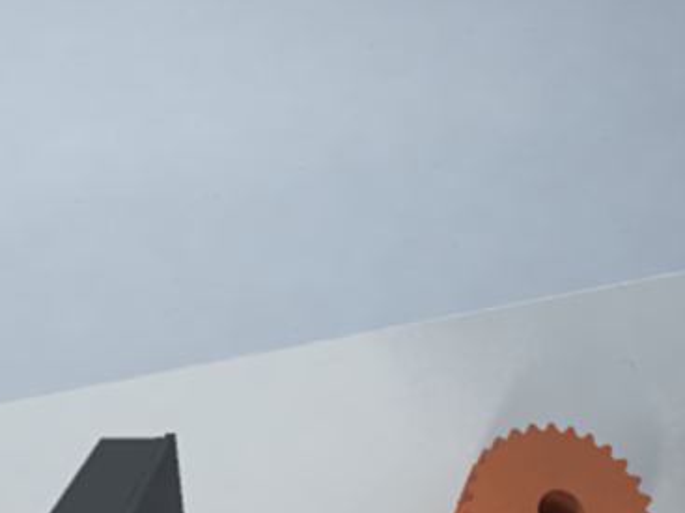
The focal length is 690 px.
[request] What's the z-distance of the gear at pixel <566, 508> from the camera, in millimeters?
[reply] About 157 mm
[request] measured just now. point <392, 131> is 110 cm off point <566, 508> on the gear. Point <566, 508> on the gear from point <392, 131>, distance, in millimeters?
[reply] 1100 mm
